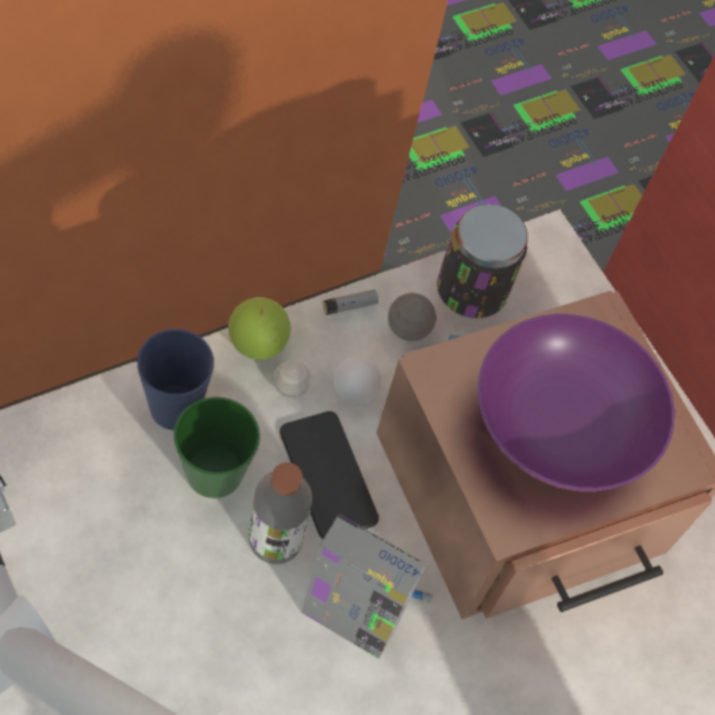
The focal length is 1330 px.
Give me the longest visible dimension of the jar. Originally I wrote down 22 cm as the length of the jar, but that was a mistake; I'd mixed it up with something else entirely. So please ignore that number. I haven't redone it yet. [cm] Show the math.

Depth ≈ 154.6 cm
Edge pixels: (465, 314), (501, 207)
Span in the image = √((501 - 465)² + (314 - 207)²) = 113 px
Actual span = depth · span in the image / focal length = 154.6 · 113 / 1330 = 13.1 cm
